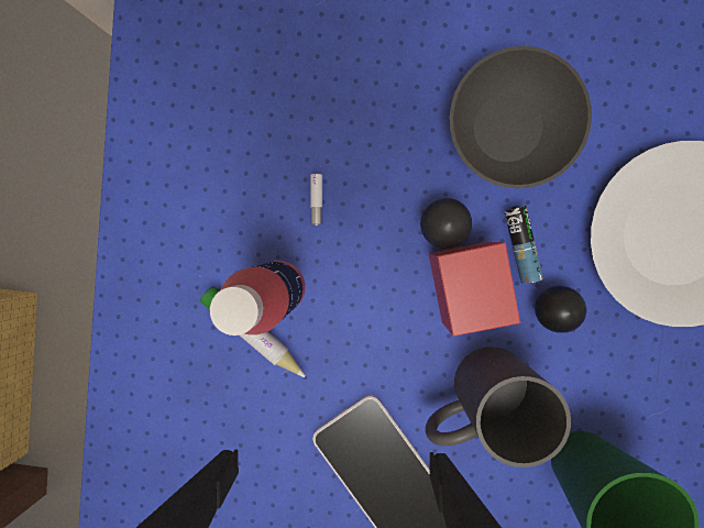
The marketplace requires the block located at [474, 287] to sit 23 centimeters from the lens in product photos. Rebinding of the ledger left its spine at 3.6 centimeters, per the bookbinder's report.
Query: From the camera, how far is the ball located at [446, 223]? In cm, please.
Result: 34.4
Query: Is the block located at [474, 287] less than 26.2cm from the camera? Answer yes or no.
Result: No
